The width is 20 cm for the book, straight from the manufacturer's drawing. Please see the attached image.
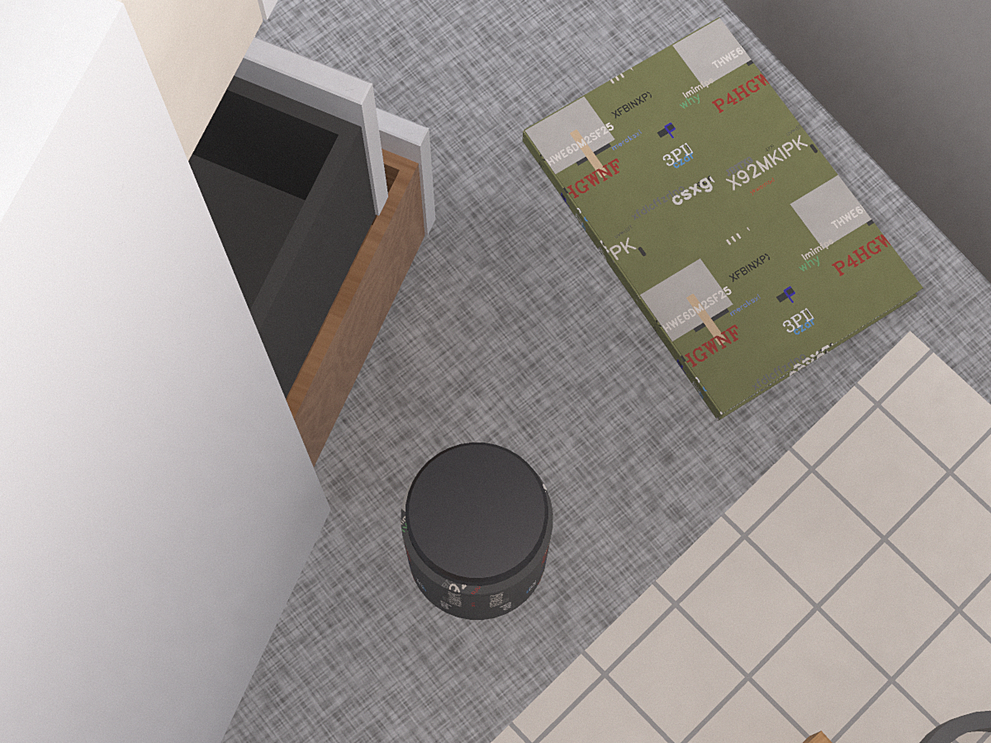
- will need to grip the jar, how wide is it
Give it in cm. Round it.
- 10 cm
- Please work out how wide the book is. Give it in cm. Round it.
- 20 cm
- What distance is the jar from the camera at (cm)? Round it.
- 112 cm
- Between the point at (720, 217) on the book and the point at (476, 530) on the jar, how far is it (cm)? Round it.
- 37 cm
